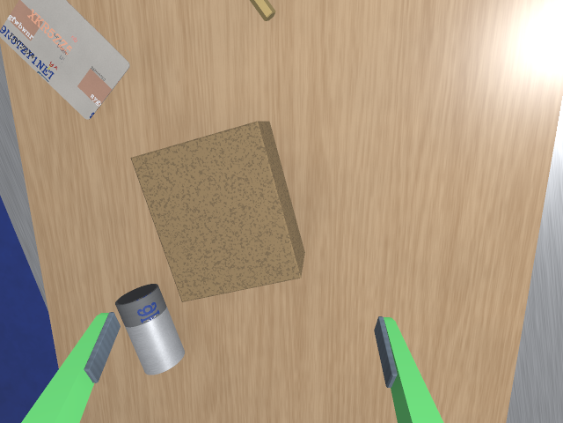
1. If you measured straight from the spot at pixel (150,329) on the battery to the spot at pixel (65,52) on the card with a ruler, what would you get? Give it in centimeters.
I get 20.8 centimetres.
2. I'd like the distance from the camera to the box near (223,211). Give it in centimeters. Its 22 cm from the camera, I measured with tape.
That's given as 22 centimetres.
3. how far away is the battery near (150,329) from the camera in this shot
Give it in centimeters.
It's 26.8 centimetres away.
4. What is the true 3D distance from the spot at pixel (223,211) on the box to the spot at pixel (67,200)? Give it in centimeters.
Straight line: 14.9 centimetres.
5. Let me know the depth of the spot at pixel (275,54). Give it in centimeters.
The camera is 24 centimetres from the spot at pixel (275,54).
